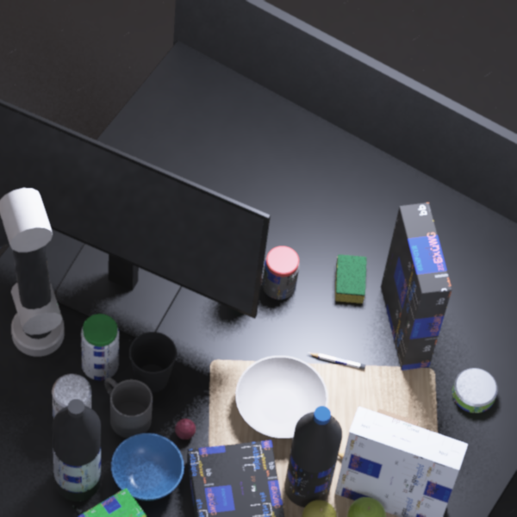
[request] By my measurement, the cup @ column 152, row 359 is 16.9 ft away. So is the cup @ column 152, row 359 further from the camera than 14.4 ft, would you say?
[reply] yep
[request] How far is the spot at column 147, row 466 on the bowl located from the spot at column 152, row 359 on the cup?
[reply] about 0.9 ft
